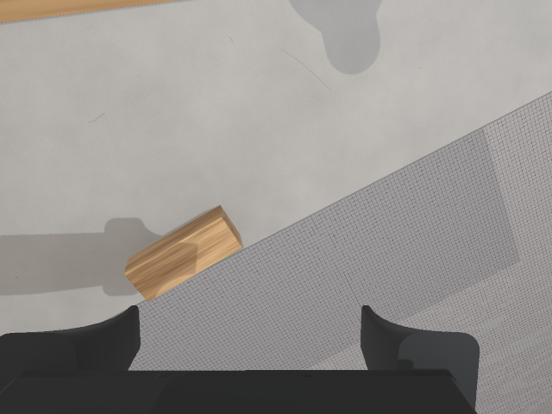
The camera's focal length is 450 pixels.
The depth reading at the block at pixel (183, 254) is 26 centimetres.
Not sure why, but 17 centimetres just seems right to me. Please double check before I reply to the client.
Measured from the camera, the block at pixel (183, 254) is 26 centimetres away.
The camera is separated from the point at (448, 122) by 28 centimetres.
